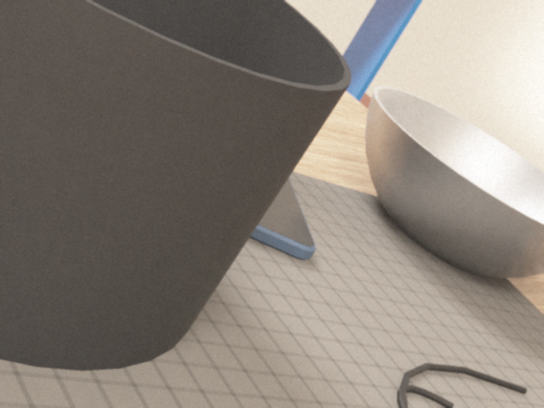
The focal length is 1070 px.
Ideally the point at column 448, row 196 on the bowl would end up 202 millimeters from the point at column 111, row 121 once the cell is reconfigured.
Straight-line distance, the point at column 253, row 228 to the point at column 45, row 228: 94 millimeters.
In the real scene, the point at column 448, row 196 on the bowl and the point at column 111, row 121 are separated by 342 millimeters, point to point.
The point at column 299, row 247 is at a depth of 529 millimeters.
